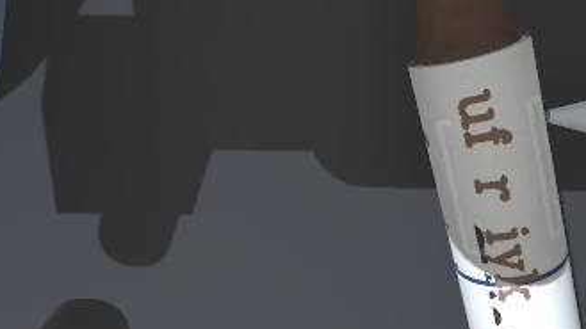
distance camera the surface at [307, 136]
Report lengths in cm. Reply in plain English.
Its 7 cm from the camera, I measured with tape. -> 7 centimeters.
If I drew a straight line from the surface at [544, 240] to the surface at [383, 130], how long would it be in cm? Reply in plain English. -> I get 2.2 centimeters.
